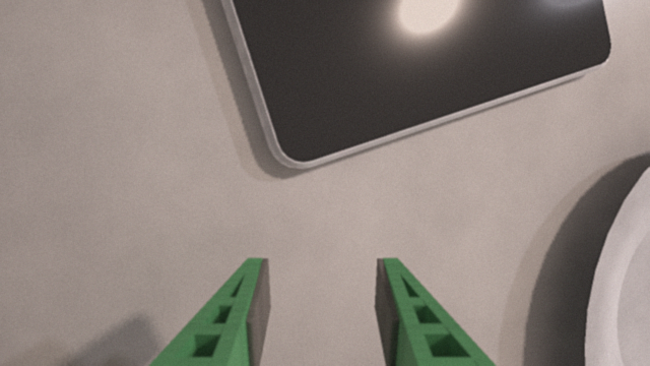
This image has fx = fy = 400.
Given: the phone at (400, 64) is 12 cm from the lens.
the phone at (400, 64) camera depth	12 cm
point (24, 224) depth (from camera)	10 cm
